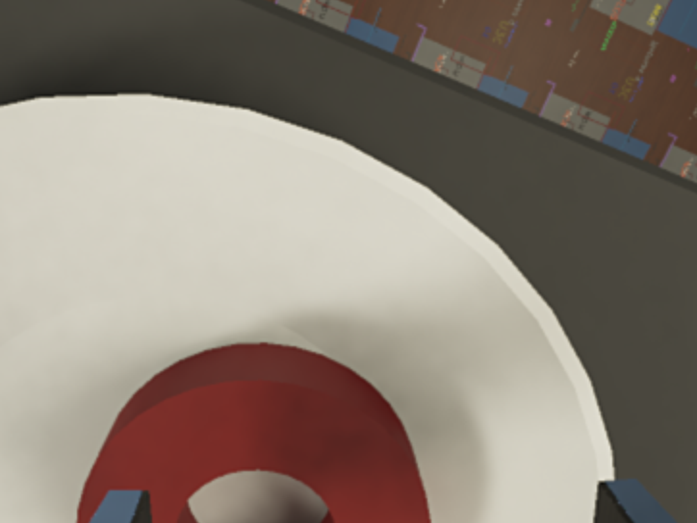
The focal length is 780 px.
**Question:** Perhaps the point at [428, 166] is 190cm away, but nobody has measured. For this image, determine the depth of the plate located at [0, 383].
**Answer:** roughly 16cm

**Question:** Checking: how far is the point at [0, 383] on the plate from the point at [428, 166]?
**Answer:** roughly 9.8cm

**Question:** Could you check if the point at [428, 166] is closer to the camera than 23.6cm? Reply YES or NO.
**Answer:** YES

